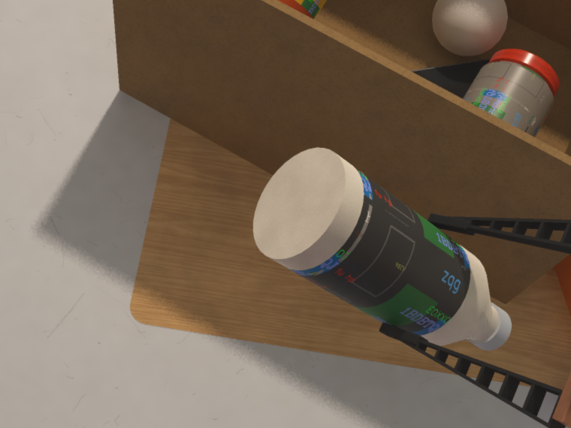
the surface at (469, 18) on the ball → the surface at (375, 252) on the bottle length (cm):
41.2
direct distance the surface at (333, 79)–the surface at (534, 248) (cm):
20.5
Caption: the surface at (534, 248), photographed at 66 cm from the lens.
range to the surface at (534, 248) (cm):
66
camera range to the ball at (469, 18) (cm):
80.3
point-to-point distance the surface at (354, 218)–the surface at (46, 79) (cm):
46
